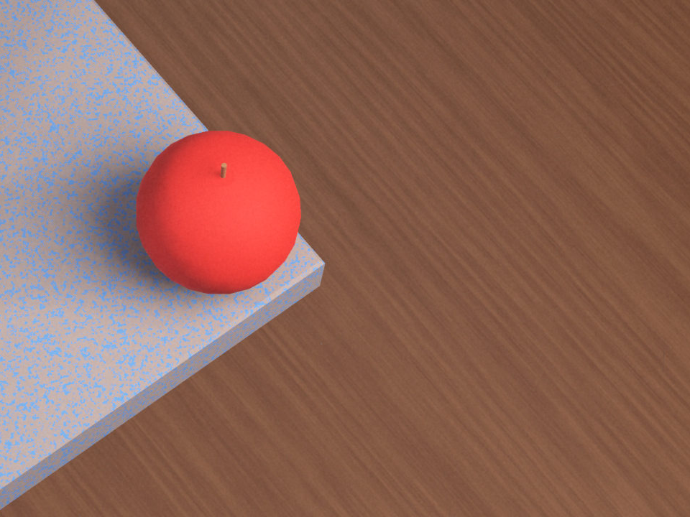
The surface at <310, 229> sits 80.7 inches from the camera.
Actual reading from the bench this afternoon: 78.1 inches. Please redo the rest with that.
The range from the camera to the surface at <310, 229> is 78.1 inches.
